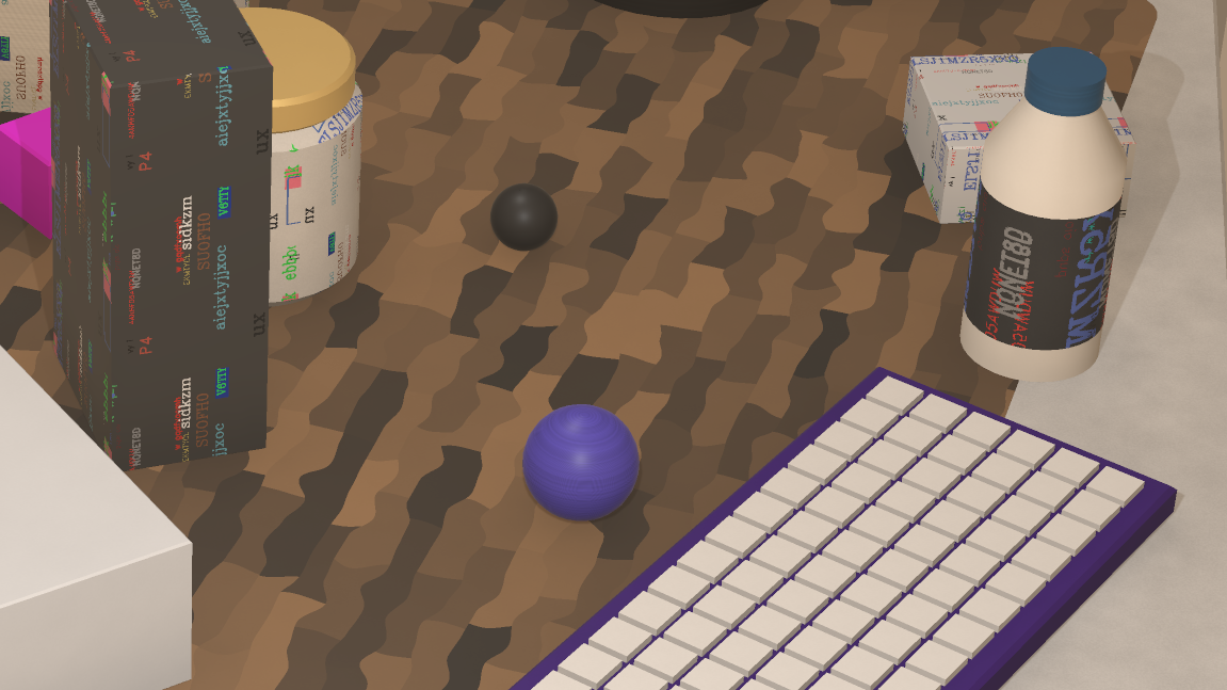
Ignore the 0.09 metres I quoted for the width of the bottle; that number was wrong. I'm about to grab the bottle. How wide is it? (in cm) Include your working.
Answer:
Distance from the camera ≈ 168.1 cm
Opposite edges: (977, 204), (1117, 223)
Size in the image = √((1117 − 977)² + (223 − 204)²) = 141 px
Focal length ≈ 4390 px
Real size = distance from the camera × size in the image / focal length = 168.1 × 141 / 4390 = 5.4 cm
